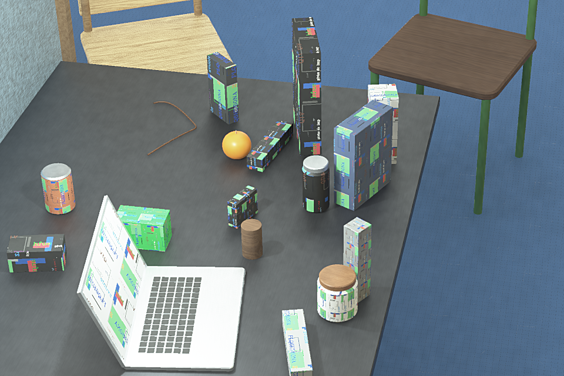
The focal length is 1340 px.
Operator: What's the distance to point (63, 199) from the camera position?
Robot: Approx. 3.31 m
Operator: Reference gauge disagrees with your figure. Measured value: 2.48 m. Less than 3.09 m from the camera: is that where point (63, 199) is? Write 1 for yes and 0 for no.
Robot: 1
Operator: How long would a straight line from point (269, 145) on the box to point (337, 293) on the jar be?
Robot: Approx. 0.52 m
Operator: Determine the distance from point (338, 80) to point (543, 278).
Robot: Approx. 1.02 m
